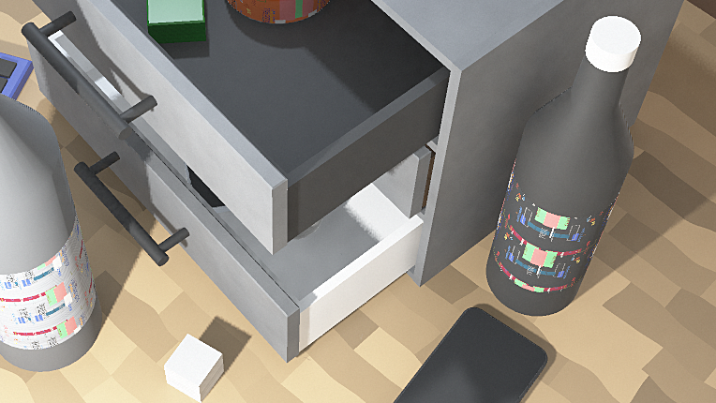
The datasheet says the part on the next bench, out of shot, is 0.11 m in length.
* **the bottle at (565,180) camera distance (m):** 0.863
